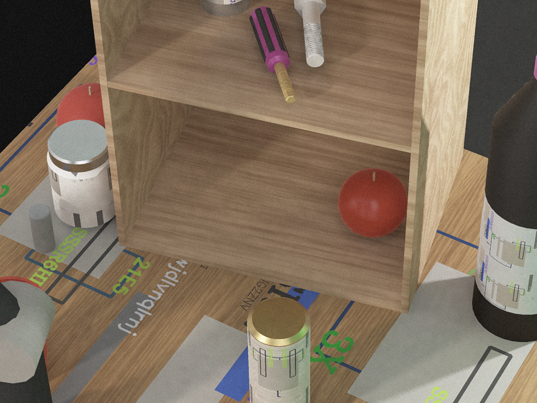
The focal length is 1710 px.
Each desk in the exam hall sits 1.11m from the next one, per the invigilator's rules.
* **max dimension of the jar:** 0.11m.
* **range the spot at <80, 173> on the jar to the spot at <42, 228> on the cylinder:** 0.06m.
